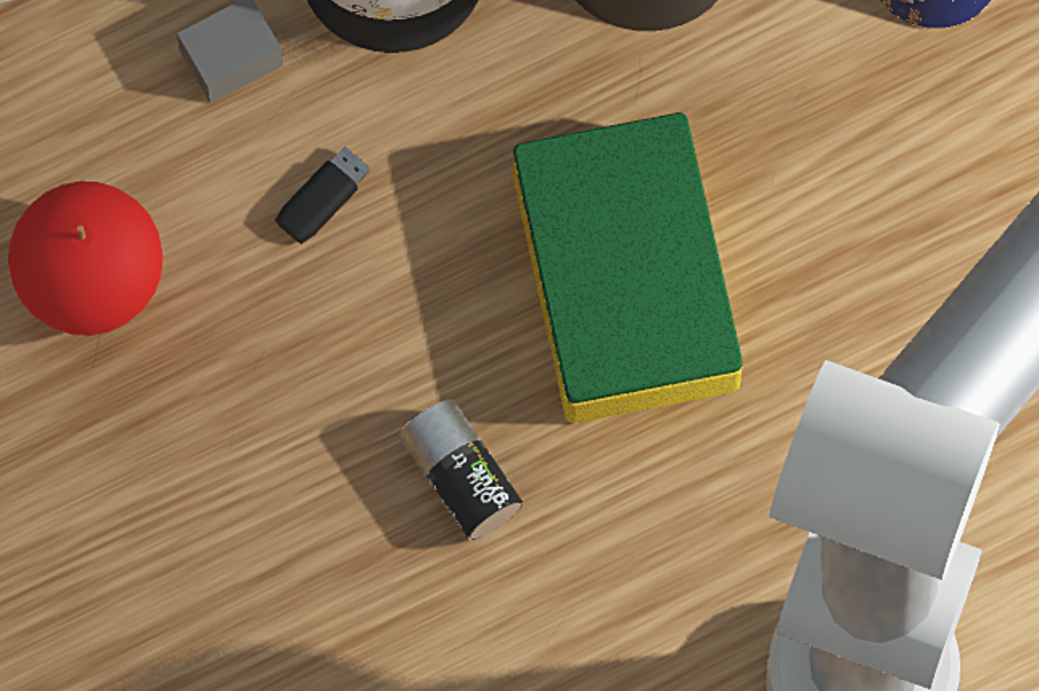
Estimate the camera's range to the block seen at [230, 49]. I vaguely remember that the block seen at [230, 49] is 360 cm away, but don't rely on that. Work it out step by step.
Real size ≈ 3.6 cm
Opposite edges: (190, 70), (270, 28)
Size in the image = sqrt((270 - 190)^2 + (70 - 28)^2) = 90 px
Focal length ≈ 7260 px
Distance = focal length * real size / size in the image = 7260 * 3.6 / 90 = 290.4 cm
